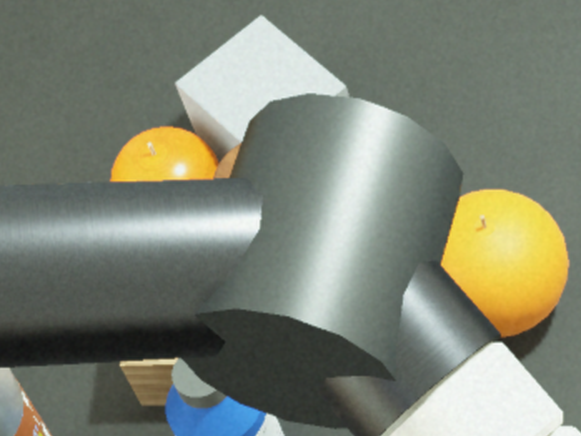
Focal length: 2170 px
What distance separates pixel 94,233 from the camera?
834 mm
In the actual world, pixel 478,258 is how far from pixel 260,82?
189 mm
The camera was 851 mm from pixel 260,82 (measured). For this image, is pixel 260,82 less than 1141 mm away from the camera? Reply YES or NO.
YES
